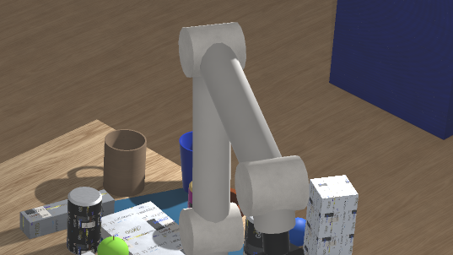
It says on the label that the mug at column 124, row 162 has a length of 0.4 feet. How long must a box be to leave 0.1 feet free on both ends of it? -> 0.6 feet
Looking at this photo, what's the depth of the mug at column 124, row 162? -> Approximately 12.1 feet
